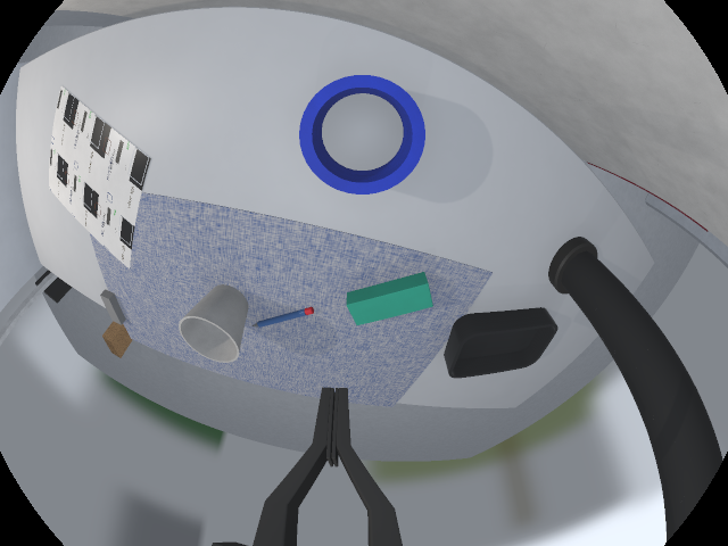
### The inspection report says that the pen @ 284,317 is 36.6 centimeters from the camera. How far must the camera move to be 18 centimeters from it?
18.6 centimeters

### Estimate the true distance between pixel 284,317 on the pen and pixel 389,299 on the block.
approx. 16.3 centimeters

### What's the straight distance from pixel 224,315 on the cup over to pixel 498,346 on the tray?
approx. 47 centimeters

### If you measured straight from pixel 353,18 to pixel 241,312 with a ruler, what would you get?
approx. 70.7 centimeters

